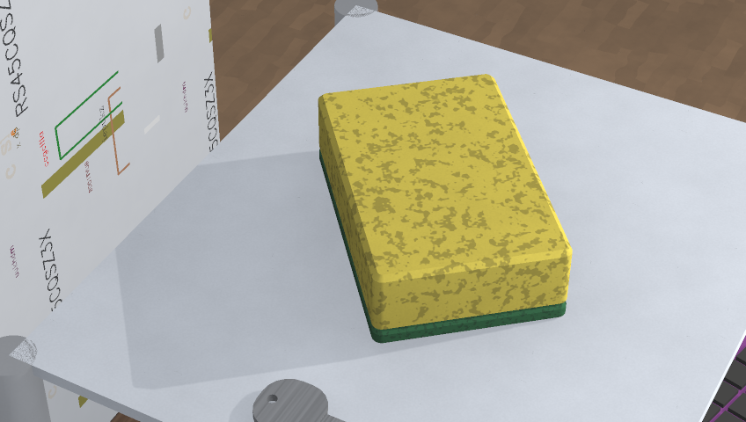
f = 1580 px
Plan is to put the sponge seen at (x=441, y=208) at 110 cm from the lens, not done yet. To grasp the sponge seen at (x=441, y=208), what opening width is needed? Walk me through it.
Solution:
Distance from the camera ≈ 59.7 cm
Edge pixels: (338, 220), (544, 190)
Span in the image = √((544 - 338)² + (220 - 190)²) = 208 px
Real span = distance from the camera × span in the image / focal length = 59.7 × 208 / 1580 = 7.9 cm
